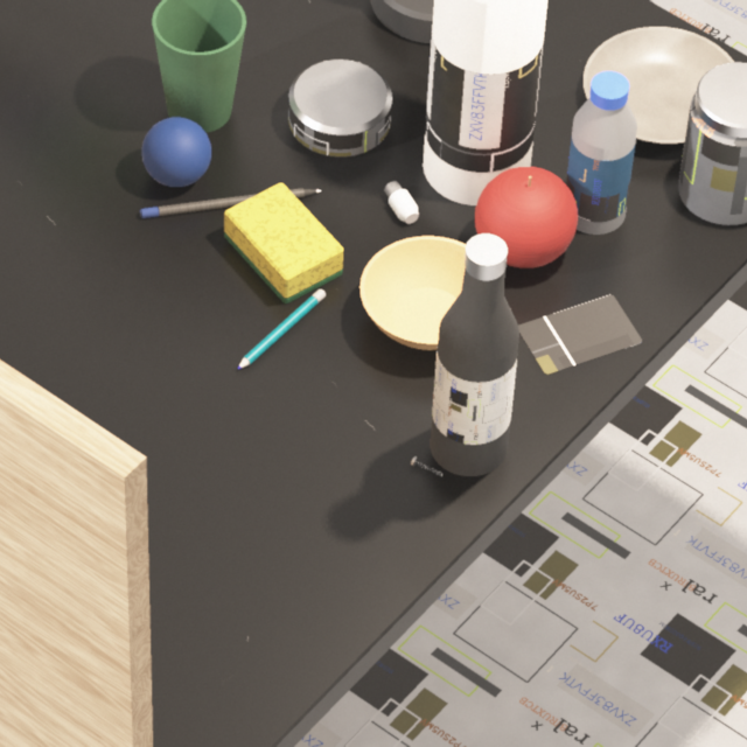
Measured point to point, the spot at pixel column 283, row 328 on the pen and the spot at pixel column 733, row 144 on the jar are 0.38 meters apart.
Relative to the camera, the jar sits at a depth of 2.85 meters.
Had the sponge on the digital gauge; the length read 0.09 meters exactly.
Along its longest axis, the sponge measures 0.09 meters.
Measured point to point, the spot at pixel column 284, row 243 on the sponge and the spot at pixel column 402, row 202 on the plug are 0.11 meters apart.
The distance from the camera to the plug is 2.82 meters.
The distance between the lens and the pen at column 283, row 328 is 2.75 meters.
